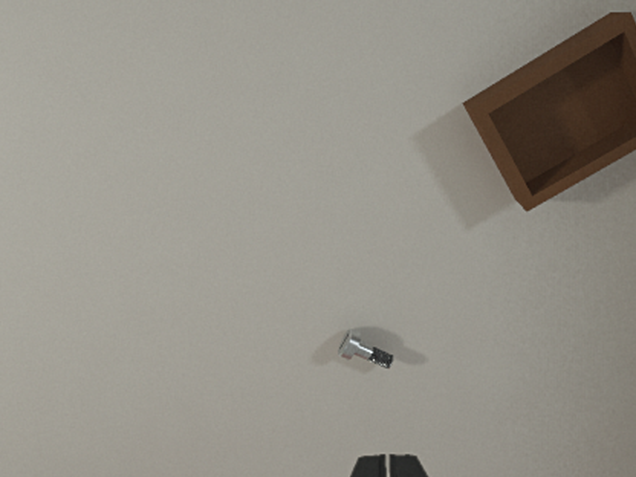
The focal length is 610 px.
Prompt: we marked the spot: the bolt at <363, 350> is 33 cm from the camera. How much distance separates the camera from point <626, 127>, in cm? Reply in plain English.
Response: The depth is 28.9 cm.

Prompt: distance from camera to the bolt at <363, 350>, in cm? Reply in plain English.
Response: It's 33 cm.

